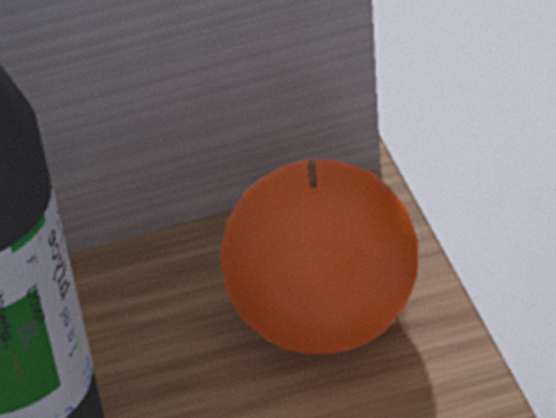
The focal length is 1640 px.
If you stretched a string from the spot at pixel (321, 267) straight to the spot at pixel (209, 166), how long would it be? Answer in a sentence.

Going straight from the spot at pixel (321, 267) to the spot at pixel (209, 166) covers 10.7 cm.

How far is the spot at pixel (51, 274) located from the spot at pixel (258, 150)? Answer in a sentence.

The straight-line distance between the spot at pixel (51, 274) and the spot at pixel (258, 150) is 16.8 cm.

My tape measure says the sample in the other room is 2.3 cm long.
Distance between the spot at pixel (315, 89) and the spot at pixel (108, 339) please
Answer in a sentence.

The segment joining the spot at pixel (315, 89) and the spot at pixel (108, 339) has a length of 12.4 cm.

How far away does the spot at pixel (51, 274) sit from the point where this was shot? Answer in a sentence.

Measured from the camera, the spot at pixel (51, 274) is 48.7 cm away.

